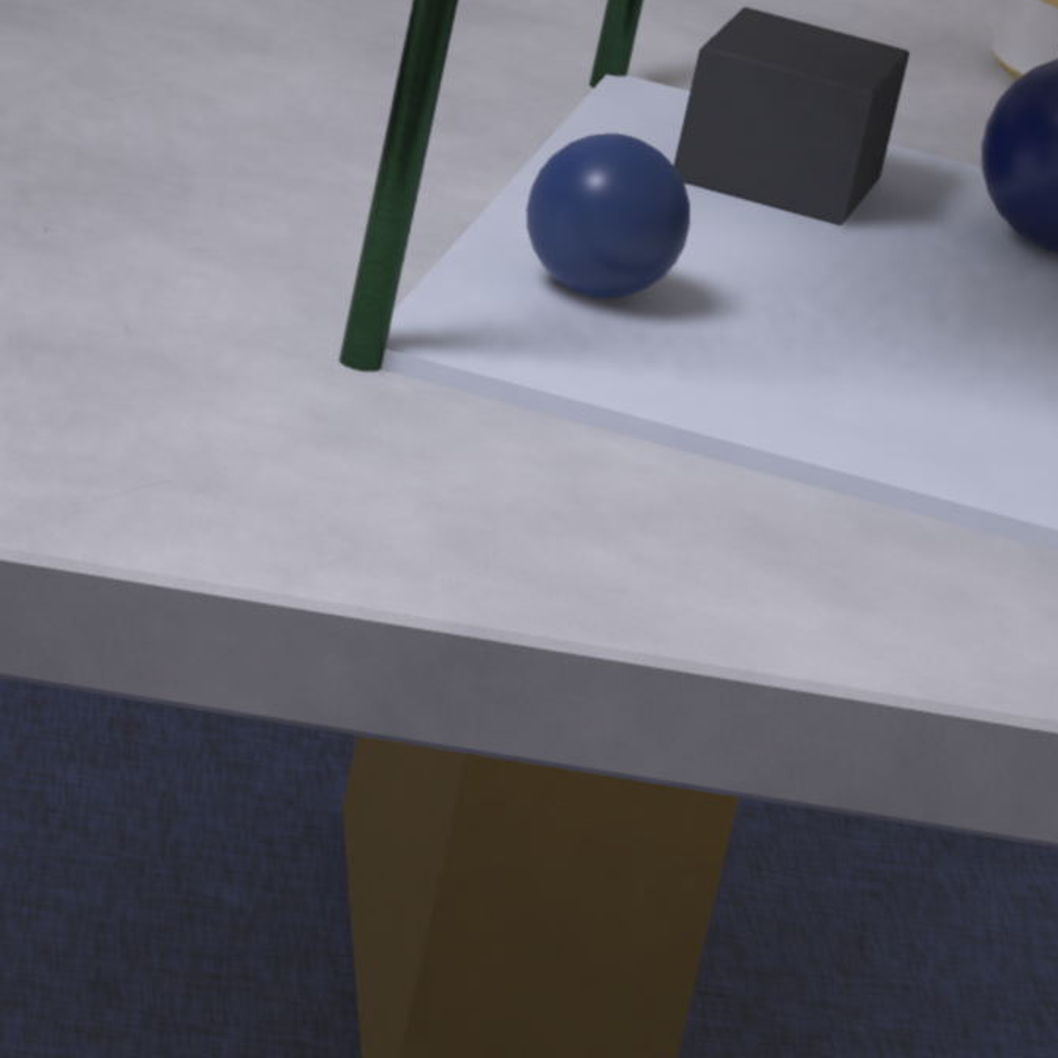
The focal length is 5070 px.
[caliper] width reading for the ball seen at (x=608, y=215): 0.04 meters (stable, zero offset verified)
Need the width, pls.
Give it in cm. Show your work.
Real size = 4.0 cm (from the question)
So the width is 4.0 cm.
